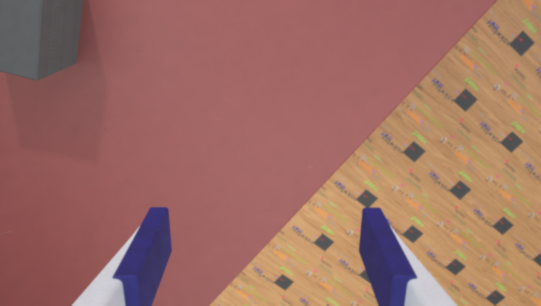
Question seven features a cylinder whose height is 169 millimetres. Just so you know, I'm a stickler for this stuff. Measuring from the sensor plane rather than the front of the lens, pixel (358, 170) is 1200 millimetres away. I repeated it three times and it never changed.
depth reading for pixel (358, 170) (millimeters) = 1200
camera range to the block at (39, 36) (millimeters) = 214
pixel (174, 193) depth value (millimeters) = 303
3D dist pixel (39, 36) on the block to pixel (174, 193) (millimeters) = 131
